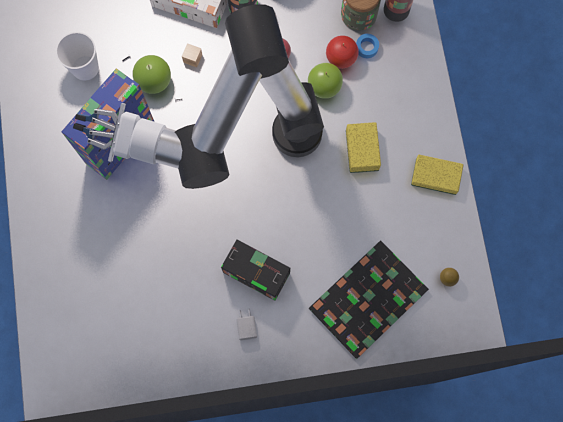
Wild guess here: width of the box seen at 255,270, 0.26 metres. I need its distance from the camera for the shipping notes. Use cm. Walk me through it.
Actual span ~ 7.2 cm
Endpoints: (247, 285), (264, 253)
Span in the image = sqrt((264 - 247)**2 + (285 - 253)**2) = 36 px
Focal length ~ 850 px
Depth = focal length * actual span / span in the image = 850 * 7.2 / 36 = 170.0 cm
